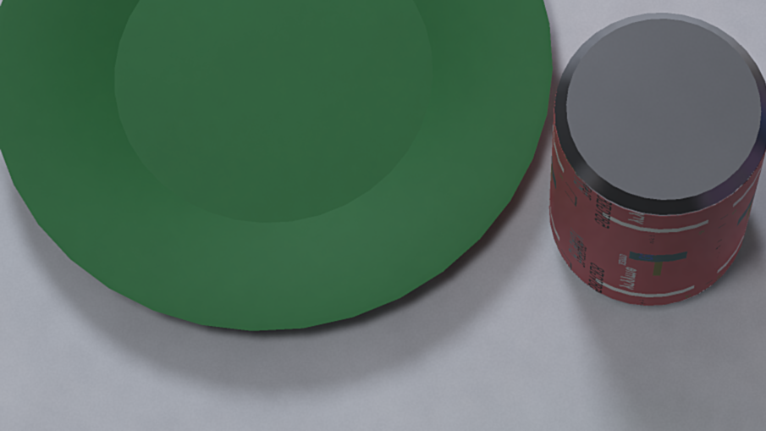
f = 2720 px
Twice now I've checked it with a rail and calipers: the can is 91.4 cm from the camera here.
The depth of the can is 91.4 cm.
